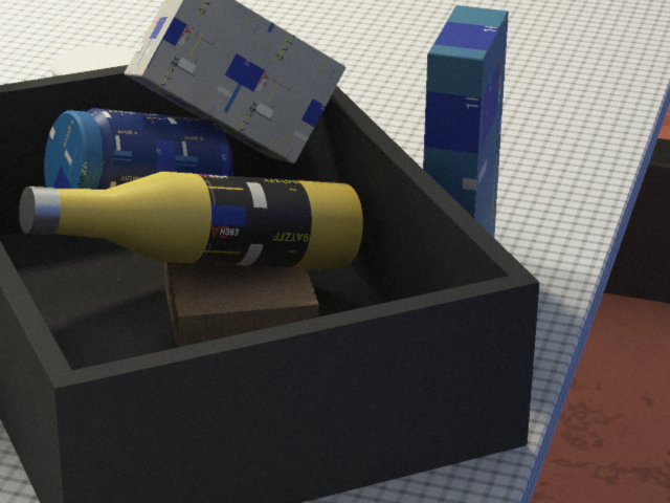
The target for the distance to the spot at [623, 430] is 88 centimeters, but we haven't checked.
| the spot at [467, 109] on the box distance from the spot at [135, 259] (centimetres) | 29 |
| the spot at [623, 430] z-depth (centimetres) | 237 |
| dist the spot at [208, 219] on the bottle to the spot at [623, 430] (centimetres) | 128 |
